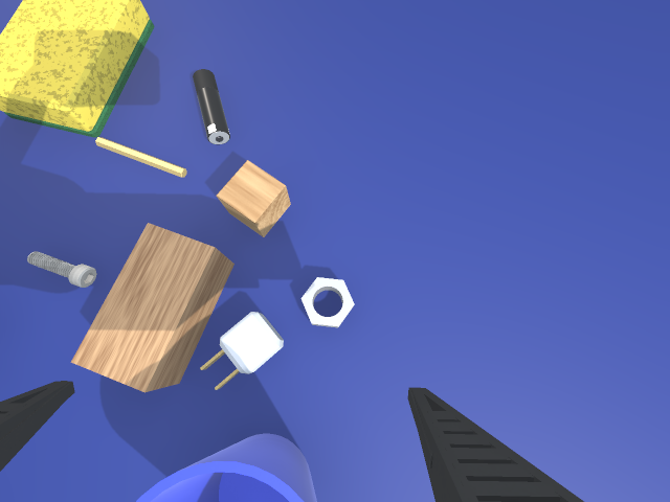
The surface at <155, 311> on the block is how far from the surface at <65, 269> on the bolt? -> About 77 mm
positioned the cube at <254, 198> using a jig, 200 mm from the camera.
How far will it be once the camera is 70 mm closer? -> 130 mm
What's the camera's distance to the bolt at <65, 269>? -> About 206 mm
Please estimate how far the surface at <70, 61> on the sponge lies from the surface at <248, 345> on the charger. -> About 220 mm
